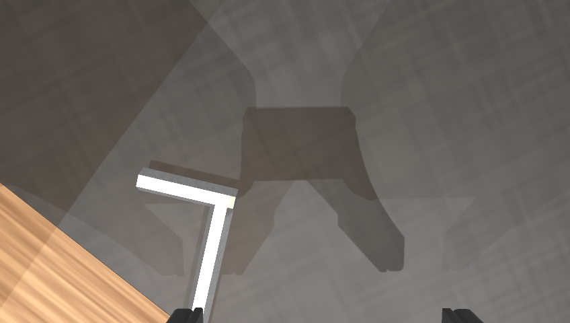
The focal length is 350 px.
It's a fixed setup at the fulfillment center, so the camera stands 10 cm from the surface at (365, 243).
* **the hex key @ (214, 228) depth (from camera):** 9.3 cm
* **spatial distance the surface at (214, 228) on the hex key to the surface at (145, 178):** 2.2 cm
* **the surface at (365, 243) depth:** 10 cm
